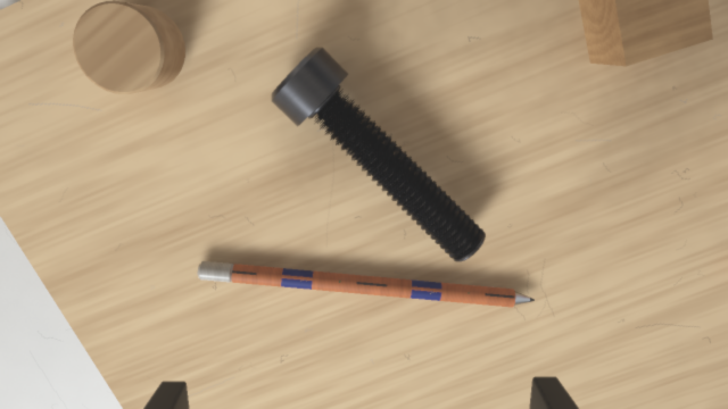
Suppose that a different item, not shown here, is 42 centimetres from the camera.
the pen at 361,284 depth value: 20.7 centimetres
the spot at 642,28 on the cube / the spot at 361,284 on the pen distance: 12.8 centimetres
